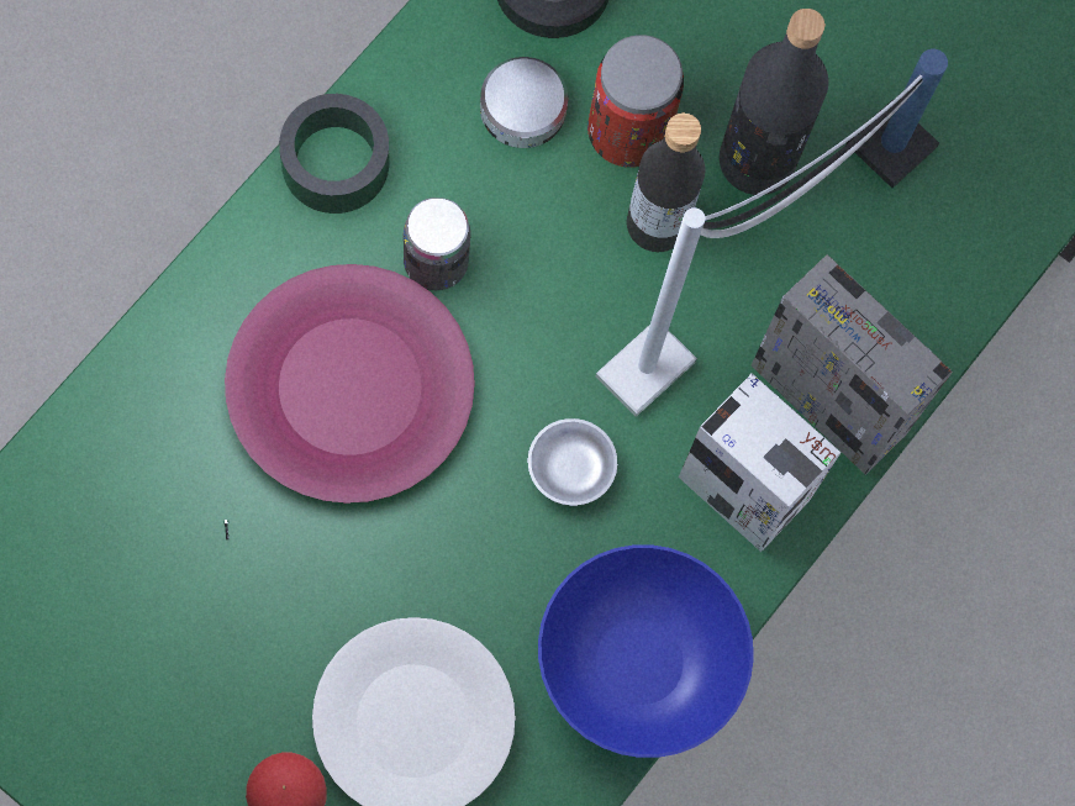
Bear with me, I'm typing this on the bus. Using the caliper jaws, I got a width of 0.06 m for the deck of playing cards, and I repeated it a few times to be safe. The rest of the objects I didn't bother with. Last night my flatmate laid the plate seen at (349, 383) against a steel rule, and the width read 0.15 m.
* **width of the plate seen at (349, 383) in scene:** 0.15 m
